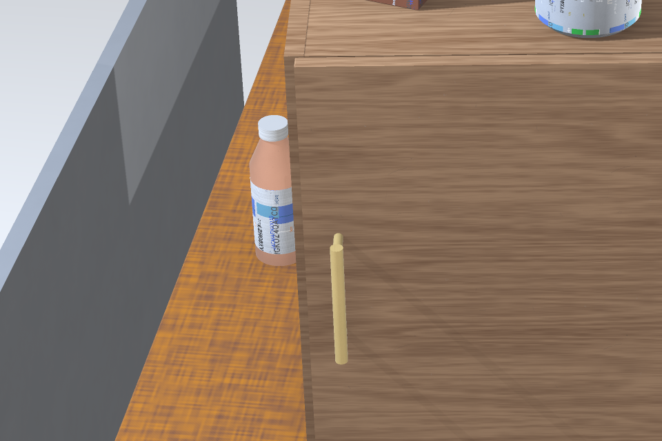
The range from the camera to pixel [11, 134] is 383 centimetres.
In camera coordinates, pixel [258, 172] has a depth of 209 centimetres.
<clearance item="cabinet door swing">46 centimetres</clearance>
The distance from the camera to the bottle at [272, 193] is 209 centimetres.
